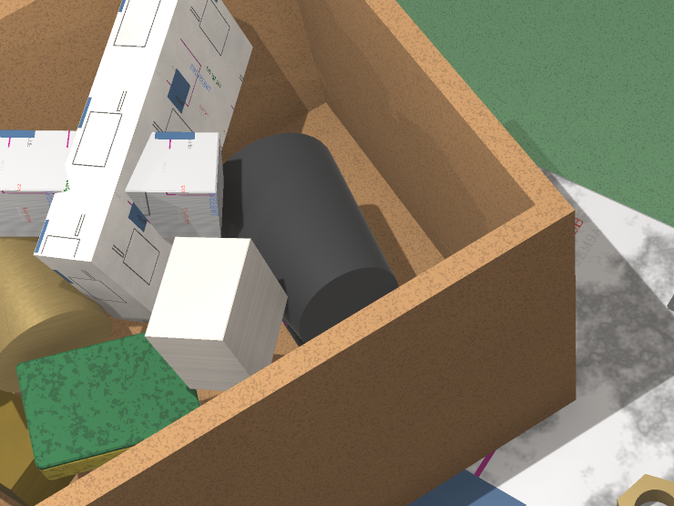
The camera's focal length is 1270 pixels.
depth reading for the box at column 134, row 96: 67 cm
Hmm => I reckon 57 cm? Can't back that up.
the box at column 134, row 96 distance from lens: 67 cm
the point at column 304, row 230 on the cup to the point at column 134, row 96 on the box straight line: 11 cm
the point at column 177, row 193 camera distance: 66 cm
